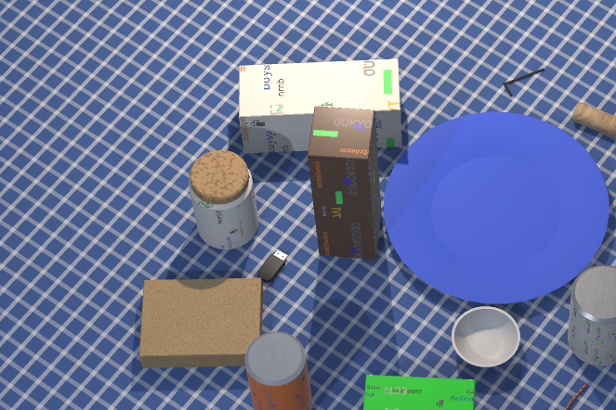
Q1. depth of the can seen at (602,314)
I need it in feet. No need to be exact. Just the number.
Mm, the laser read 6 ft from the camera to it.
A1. 6

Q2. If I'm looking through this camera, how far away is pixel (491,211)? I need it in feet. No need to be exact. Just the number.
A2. 7

